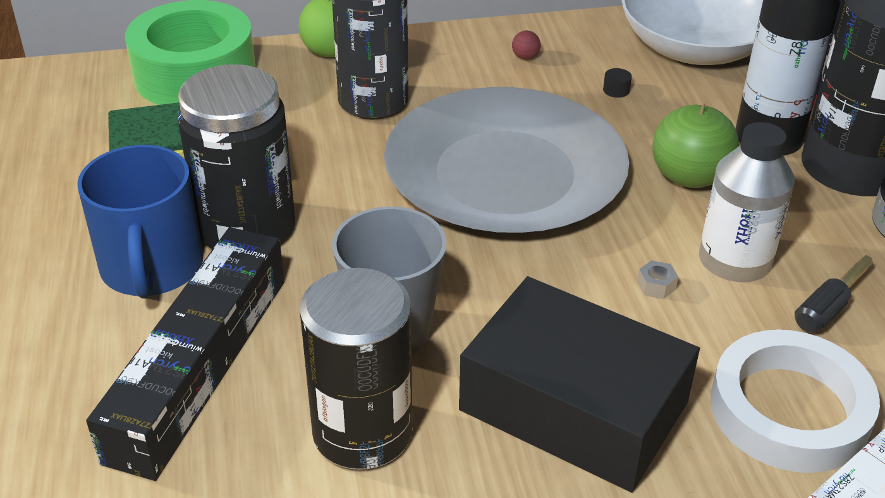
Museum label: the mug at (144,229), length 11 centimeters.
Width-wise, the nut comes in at 2.8 centimeters.
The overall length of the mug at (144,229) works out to 11 centimeters.
